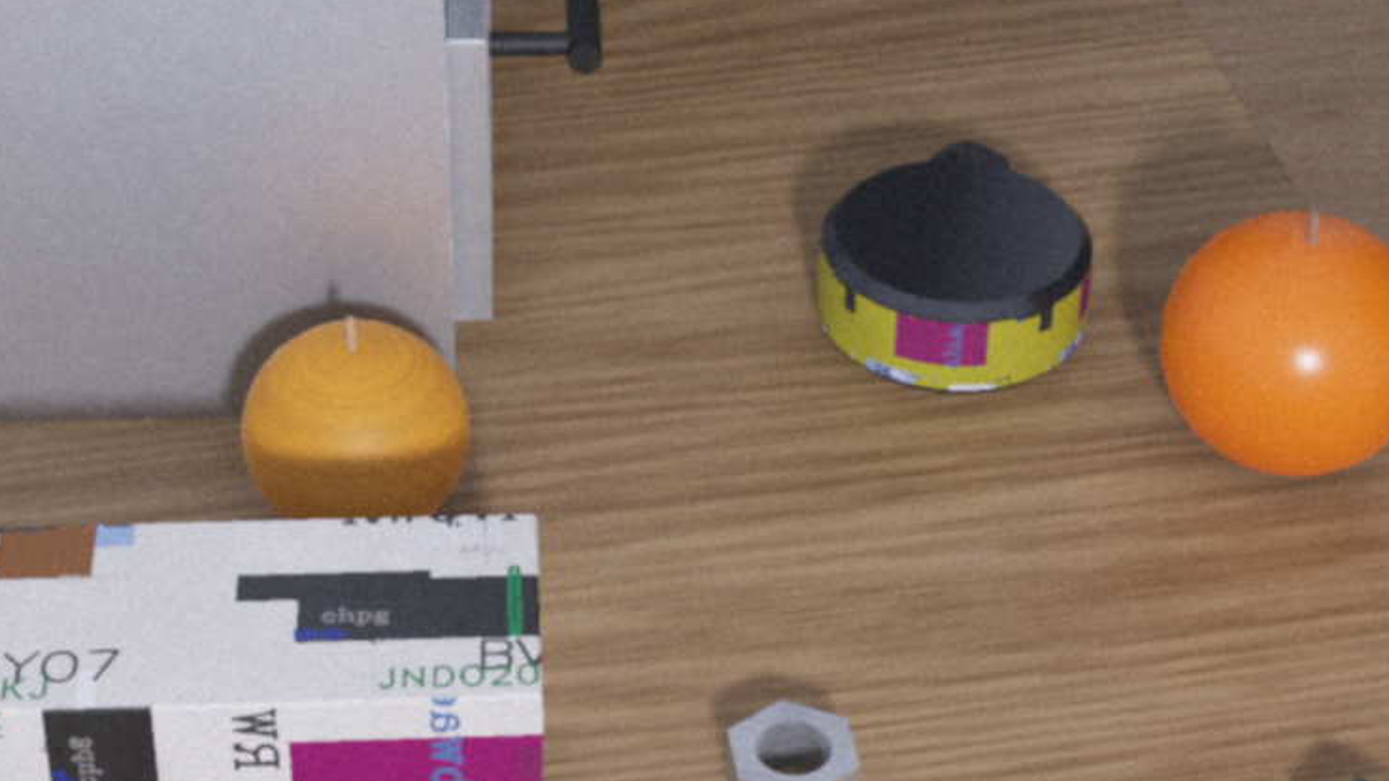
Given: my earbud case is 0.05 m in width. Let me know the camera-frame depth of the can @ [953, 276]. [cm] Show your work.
True size: about 8.3 cm
Edge pixels: (820, 277), (1089, 277)
Size in the image = 1089 - 820 = 269 px
Focal length: about 3380 px
Depth = focal length * true size / size in the image = 3380 * 8.3 / 269 = 104.3 cm
